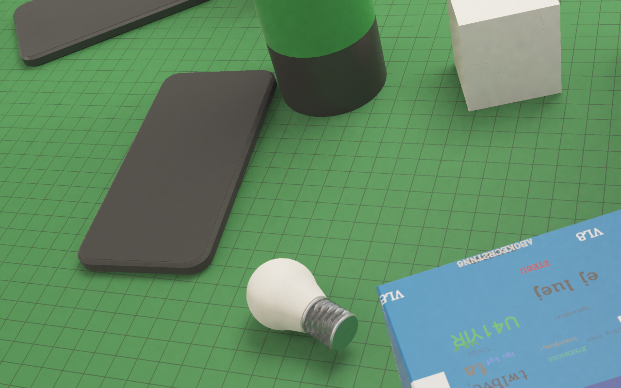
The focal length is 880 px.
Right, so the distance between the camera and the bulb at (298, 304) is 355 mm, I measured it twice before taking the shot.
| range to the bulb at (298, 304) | 355 mm |
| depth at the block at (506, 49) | 424 mm |
